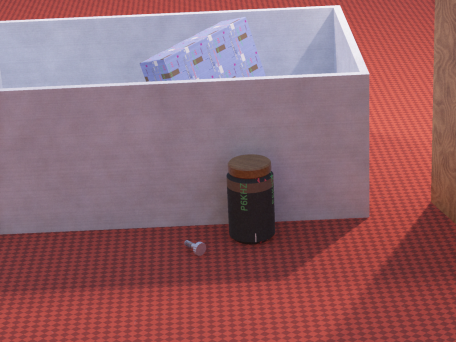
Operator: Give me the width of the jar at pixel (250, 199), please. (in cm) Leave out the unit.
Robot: 6
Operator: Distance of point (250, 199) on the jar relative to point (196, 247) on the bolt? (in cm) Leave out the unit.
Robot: 10
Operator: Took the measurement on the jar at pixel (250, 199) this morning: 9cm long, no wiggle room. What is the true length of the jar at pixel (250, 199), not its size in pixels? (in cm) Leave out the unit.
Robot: 9
